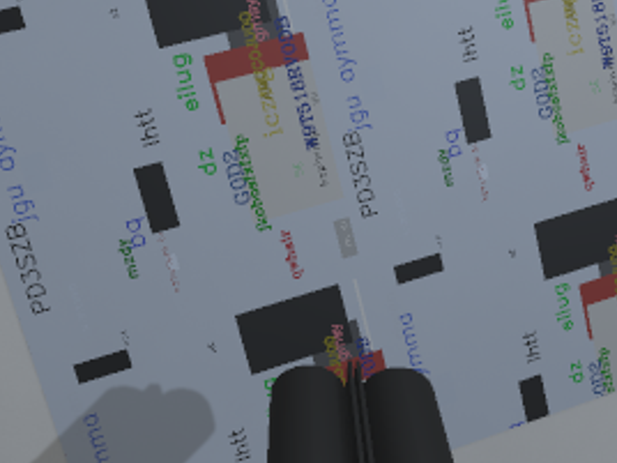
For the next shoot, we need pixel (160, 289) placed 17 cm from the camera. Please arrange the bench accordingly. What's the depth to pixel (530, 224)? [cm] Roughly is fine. 18 cm
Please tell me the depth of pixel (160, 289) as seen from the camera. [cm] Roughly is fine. 16 cm
